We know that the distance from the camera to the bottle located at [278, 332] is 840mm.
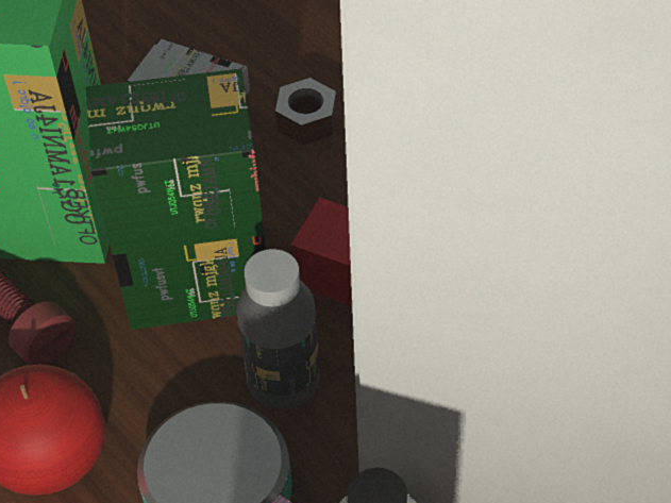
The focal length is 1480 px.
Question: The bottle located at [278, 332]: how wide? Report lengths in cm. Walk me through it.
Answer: Depth ~ 84.0 cm (given)
Edges: (239, 333), (315, 325)
Span in the image = sqrt((315 - 239)**2 + (333 - 325)**2) = 76 px
Real span = depth * span in the image / focal length = 84.0 * 76 / 1480 = 4.3 cm
